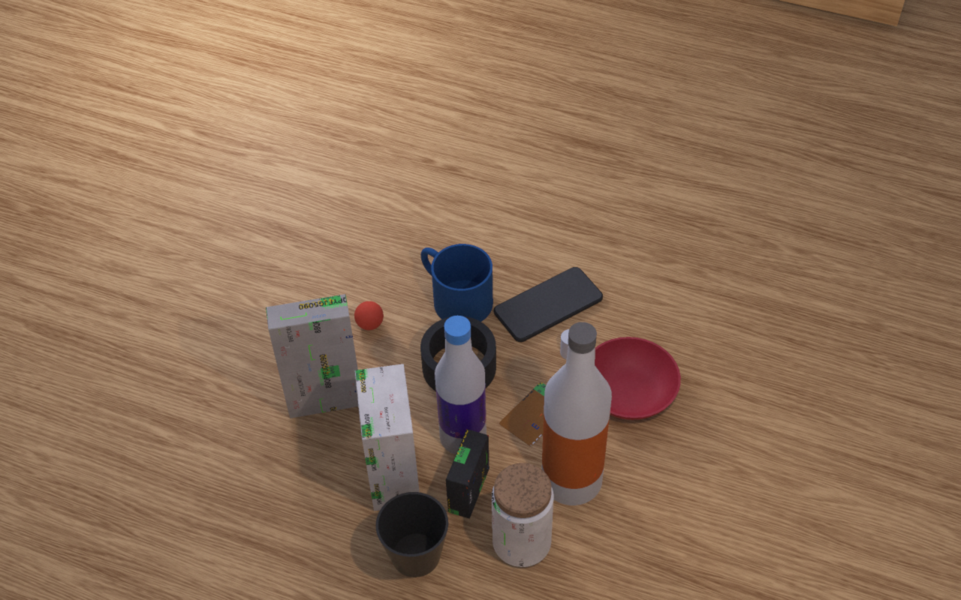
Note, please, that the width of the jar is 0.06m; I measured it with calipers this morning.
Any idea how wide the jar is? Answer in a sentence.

The stated value is 0.06m.

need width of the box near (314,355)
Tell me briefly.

0.08m

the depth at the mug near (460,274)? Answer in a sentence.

The depth is 1.58m.

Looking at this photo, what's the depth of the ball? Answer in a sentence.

The depth is 1.52m.

